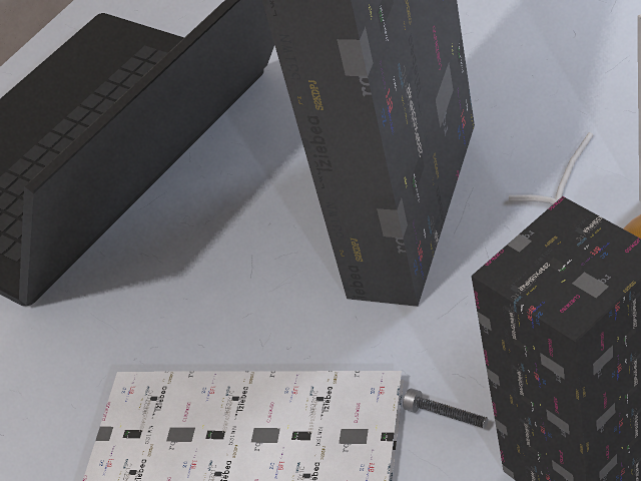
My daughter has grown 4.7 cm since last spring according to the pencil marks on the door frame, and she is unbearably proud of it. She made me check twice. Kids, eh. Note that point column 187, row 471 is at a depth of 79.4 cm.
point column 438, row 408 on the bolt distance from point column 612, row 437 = 14.9 cm
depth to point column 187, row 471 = 79.4 cm
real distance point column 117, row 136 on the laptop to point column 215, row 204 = 16.1 cm
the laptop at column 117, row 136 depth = 84 cm
